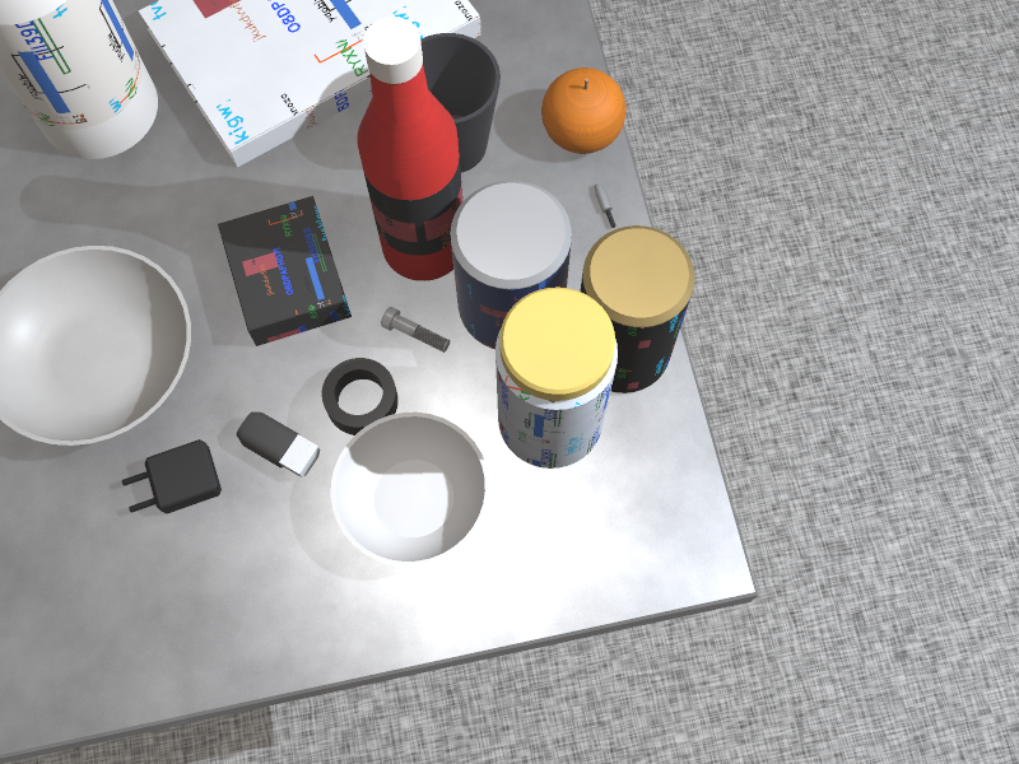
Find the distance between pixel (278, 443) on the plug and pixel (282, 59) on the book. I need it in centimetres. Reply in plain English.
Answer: The 3D distance between pixel (278, 443) on the plug and pixel (282, 59) on the book comes to 29.4 centimetres.
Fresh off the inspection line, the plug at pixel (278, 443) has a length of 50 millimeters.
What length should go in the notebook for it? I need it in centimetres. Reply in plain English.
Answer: The longest visible dimension of the plug at pixel (278, 443) is 5 centimetres.
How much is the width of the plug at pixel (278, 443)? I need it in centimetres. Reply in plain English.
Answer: The plug at pixel (278, 443) has a width of 2.3 centimetres.
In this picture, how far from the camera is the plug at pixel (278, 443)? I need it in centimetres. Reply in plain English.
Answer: The distance between the lens and the plug at pixel (278, 443) is 69.9 centimetres.
